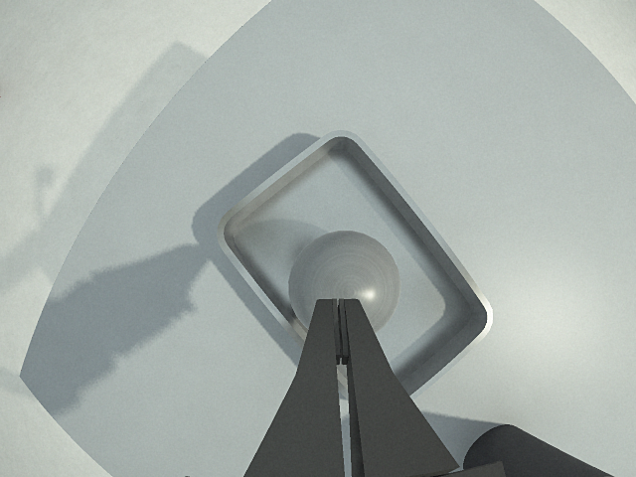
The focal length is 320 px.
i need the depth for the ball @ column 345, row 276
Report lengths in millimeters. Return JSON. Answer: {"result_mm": 137}
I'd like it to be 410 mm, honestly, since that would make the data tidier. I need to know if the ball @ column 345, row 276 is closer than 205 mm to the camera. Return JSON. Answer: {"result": true}
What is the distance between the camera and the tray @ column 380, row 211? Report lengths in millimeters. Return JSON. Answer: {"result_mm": 197}
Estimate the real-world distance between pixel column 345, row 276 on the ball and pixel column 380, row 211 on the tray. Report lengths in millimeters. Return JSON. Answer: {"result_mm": 75}
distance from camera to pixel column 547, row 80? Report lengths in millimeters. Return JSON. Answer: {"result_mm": 210}
